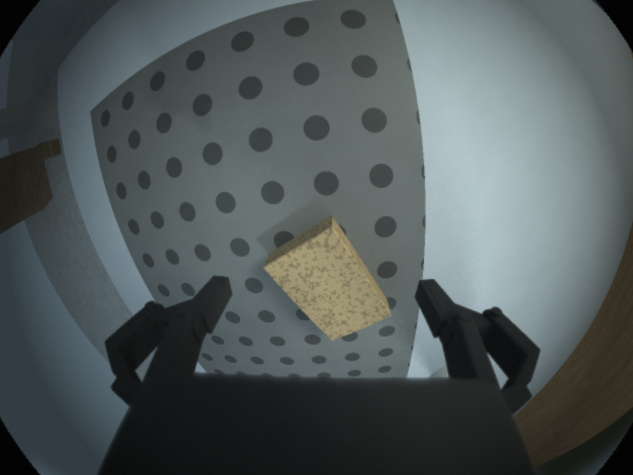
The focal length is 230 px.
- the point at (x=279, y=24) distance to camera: 12 cm
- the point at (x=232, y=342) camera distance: 26.8 cm
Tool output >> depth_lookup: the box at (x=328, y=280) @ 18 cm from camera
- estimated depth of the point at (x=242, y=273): 21.3 cm
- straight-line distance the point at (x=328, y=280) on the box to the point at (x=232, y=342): 17.8 cm
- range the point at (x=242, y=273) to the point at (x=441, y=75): 25.1 cm
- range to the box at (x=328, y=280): 18 cm
